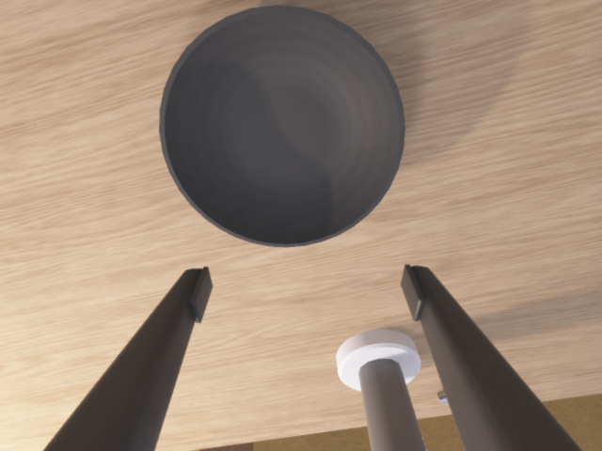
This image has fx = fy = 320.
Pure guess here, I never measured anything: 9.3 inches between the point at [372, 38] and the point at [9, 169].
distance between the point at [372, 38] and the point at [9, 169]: 10.5 inches.
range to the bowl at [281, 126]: 8.4 inches.
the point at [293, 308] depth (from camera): 12.4 inches.
